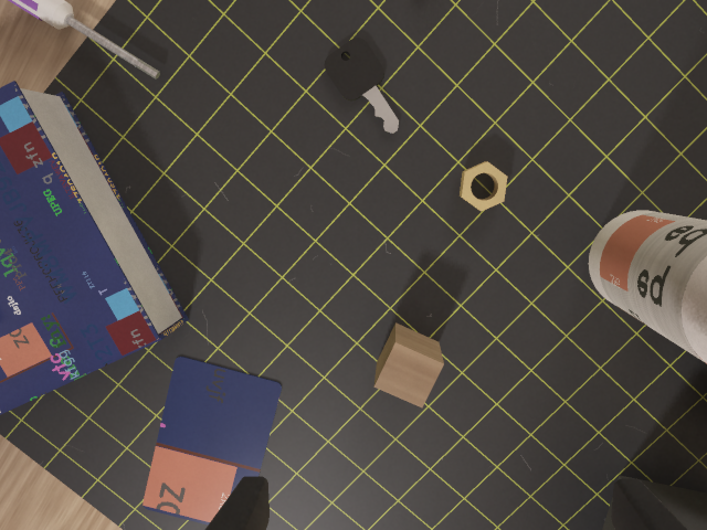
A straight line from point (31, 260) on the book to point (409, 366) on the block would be 6.5 inches long.
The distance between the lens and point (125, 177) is 10.5 inches.
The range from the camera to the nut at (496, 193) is 9.6 inches.
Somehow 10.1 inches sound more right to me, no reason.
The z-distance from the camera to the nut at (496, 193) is 9.6 inches.
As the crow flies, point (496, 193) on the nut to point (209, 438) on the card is 7.3 inches.
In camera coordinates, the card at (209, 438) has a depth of 11.2 inches.
